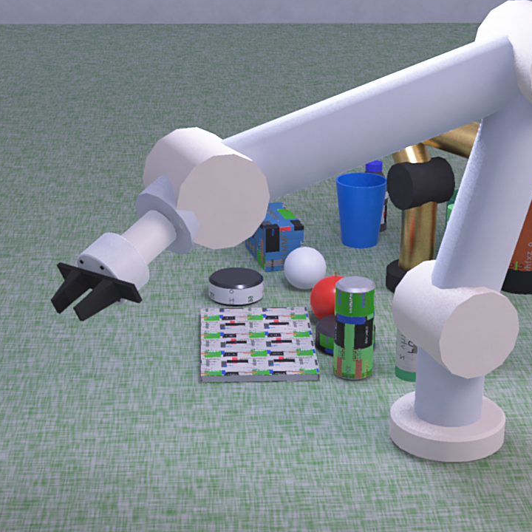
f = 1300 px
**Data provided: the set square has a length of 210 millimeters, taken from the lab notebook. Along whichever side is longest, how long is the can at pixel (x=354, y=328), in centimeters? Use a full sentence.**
The longest visible dimension of the can at pixel (x=354, y=328) is 14cm.

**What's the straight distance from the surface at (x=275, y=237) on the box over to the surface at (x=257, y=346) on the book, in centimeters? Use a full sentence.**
The vector from the surface at (x=275, y=237) on the box to the surface at (x=257, y=346) on the book has a length of 33cm.

